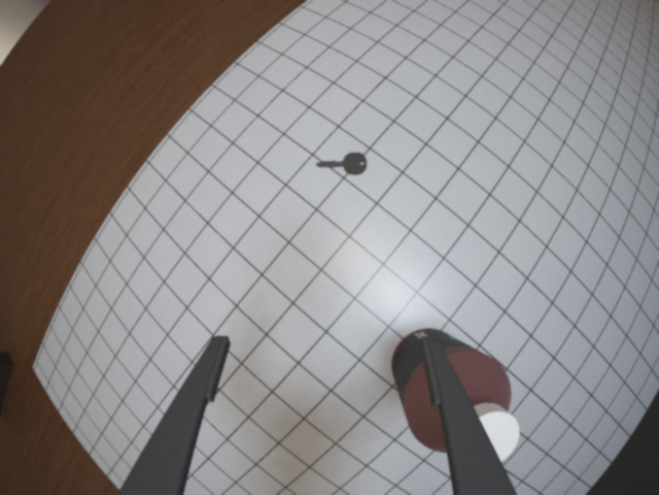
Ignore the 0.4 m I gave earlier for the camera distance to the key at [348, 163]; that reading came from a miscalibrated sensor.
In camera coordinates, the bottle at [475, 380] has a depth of 0.15 m.
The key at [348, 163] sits 0.31 m from the camera.
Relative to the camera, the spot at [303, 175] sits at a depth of 0.32 m.
